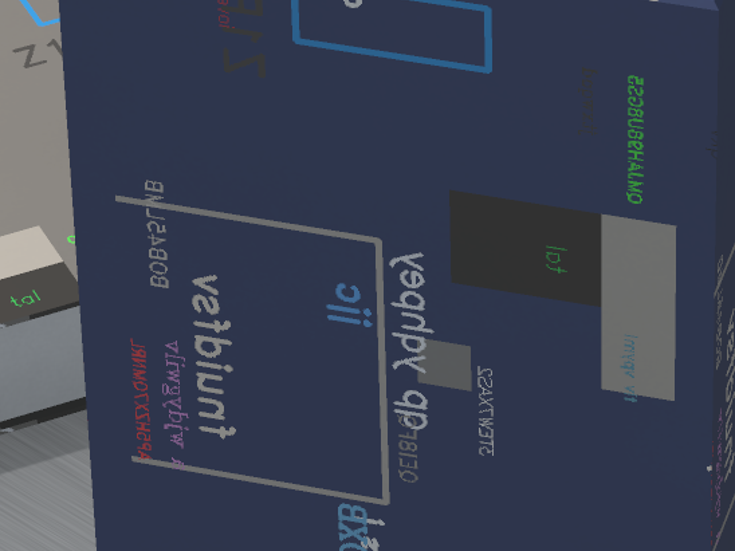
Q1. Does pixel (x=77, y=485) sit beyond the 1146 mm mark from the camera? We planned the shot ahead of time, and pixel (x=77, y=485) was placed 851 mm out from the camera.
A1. Nope

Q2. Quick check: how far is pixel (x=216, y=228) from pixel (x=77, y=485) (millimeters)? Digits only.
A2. 161

